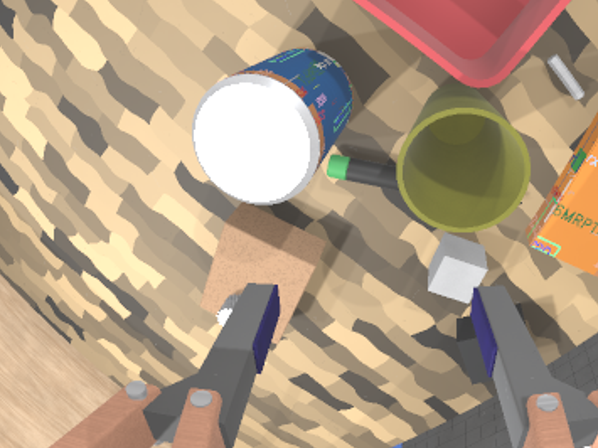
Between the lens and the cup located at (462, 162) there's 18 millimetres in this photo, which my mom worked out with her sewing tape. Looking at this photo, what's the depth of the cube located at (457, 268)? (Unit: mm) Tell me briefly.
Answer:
Its depth is about 327 millimetres.
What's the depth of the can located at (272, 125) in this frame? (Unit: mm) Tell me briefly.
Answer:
Maybe 231 millimetres.
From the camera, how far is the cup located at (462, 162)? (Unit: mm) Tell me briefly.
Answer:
About 289 millimetres, going by the photo. Is 18 millimetres a typo?
